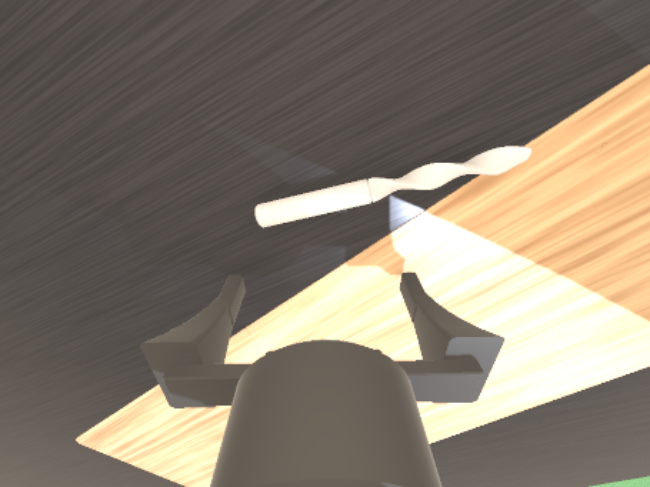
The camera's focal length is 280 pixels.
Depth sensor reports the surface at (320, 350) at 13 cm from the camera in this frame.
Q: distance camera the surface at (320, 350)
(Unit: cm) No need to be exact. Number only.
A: 13
